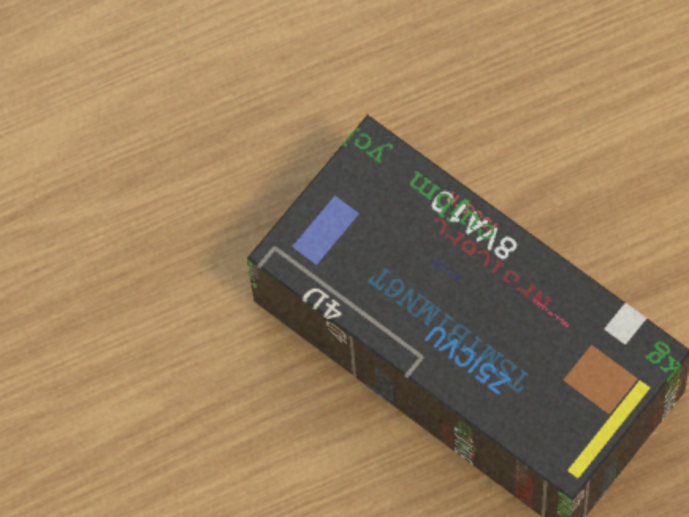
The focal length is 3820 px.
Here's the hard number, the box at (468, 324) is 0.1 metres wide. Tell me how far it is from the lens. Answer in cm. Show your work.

Actual size ≈ 10.0 cm, as given
Opposite edges: (401, 412), (532, 235)
Size in the image = √((532 - 401)² + (412 - 235)²) = 220 px
Distance = focal length · actual size / size in the image = 3820 · 10.0 / 220 = 173.6 cm
